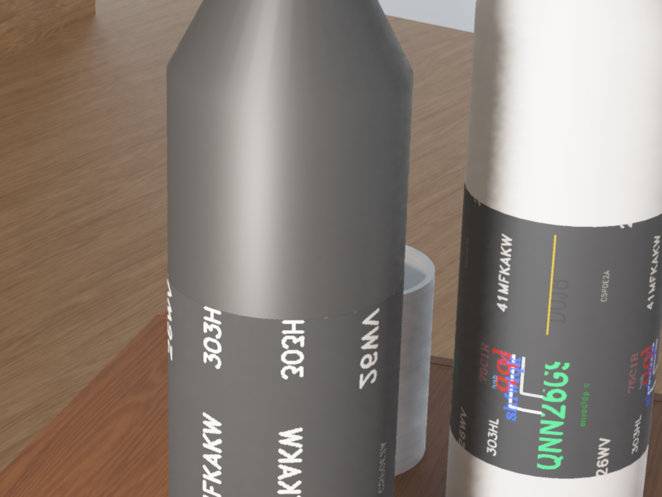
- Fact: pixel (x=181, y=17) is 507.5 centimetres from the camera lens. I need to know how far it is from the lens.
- 507.5 centimetres
